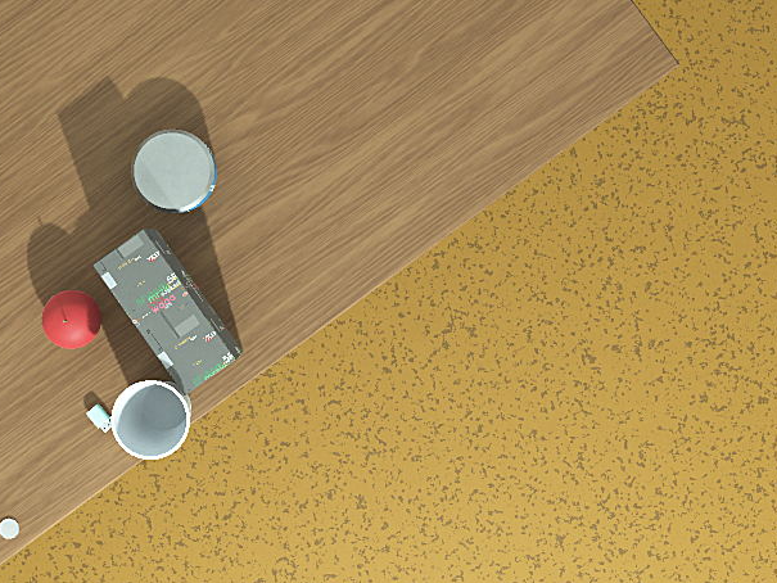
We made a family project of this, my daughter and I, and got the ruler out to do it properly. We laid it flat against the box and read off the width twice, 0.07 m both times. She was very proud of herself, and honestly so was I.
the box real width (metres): 0.07
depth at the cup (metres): 1.47
